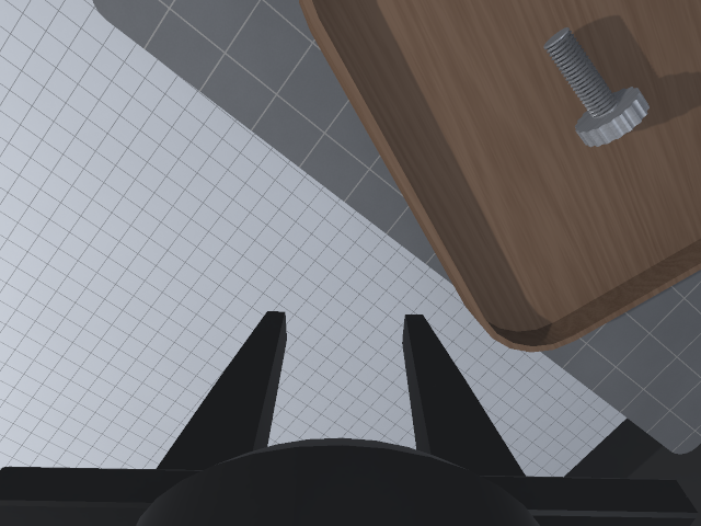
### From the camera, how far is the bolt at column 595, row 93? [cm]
About 19.8 centimeters.

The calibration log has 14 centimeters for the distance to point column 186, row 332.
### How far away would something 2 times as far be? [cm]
28 centimeters.

